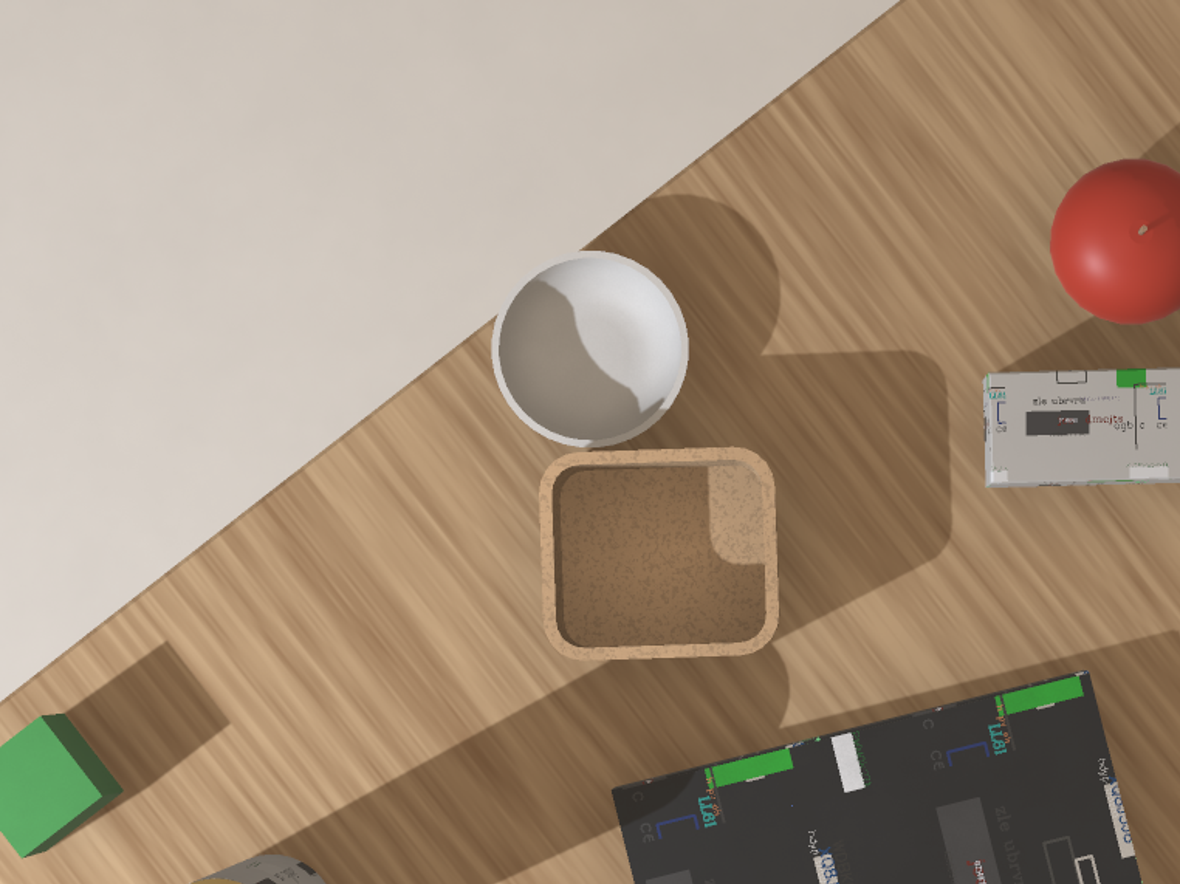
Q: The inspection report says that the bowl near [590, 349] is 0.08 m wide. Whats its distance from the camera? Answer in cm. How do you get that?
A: Real size = 8.0 cm (your figure)
Edge pixels: (493, 349), (688, 349)
Size in the image = 688 - 493 = 195 px
Focal length ≈ 3100 px
Depth = focal length · real size / size in the image = 3100 · 8.0 / 195 = 127.2 cm
